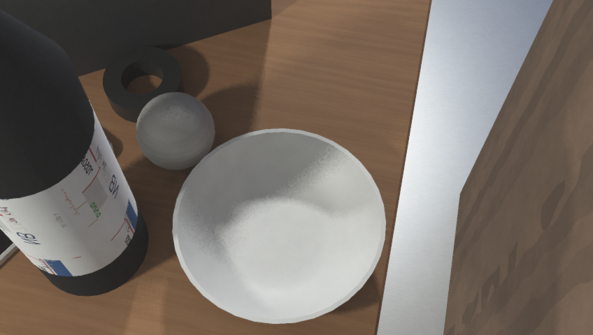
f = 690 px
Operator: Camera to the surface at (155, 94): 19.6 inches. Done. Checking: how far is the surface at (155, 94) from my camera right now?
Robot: It's 19.6 inches away.
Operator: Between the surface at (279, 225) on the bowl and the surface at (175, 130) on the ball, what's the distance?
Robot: Straight line: 3.7 inches.
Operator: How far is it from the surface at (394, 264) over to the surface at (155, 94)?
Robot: 32.5 inches
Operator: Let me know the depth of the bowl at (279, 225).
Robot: The depth is 18.3 inches.
